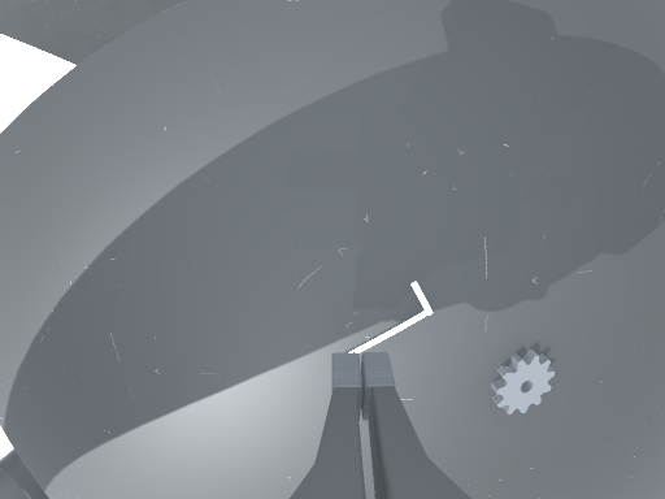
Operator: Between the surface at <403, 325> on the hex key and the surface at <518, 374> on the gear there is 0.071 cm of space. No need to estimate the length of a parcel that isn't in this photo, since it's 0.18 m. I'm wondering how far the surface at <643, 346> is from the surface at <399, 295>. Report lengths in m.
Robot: 0.19 m
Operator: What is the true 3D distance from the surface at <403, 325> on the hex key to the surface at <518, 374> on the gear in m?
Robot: 0.071 cm can't be right. It looks like about 0.071 m.
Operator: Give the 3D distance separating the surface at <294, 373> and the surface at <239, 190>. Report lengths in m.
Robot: 0.093 m
